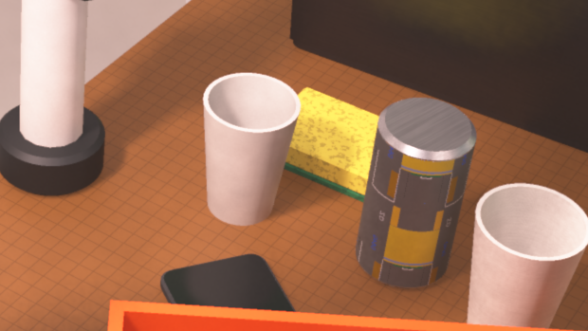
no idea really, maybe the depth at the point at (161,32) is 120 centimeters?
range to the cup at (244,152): 116.2 centimeters
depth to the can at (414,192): 112.2 centimeters
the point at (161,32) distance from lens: 138.7 centimeters
